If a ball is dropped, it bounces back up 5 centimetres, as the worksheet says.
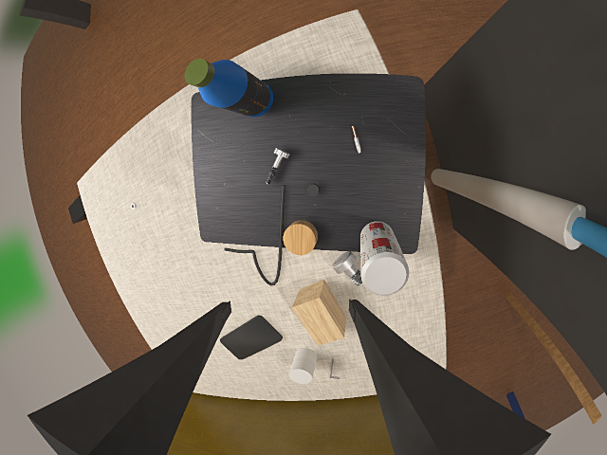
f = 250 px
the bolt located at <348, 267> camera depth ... 36 centimetres.
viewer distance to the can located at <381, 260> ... 25 centimetres.
